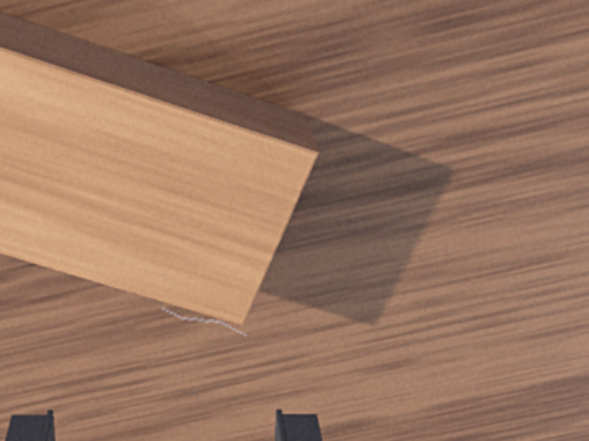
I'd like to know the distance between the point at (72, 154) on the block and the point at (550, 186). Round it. 11 centimetres.
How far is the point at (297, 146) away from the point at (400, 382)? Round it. 8 centimetres.
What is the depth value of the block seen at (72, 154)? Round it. 20 centimetres.
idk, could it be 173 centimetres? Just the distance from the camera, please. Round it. 20 centimetres.
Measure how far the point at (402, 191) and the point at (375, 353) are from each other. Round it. 4 centimetres.
